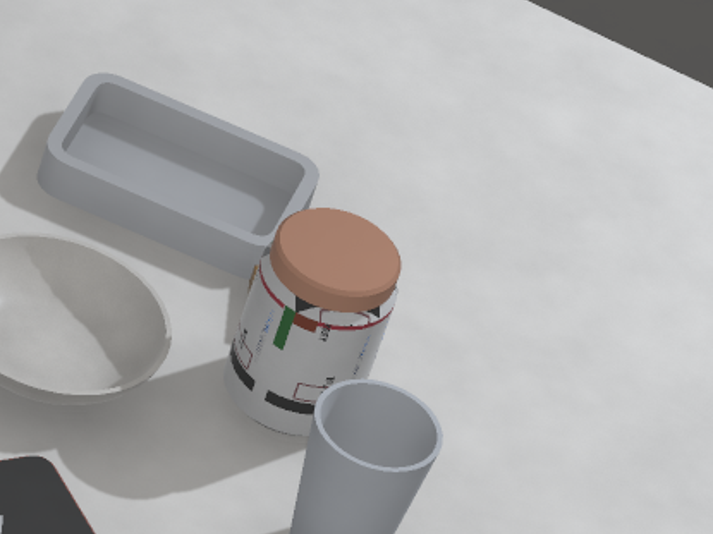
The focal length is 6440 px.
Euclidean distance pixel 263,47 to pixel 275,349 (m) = 0.32
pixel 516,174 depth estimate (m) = 3.57
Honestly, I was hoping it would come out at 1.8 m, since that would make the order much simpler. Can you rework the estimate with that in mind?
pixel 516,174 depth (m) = 3.57
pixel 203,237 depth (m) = 3.43
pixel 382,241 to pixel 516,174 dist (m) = 0.26
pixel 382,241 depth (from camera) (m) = 3.33
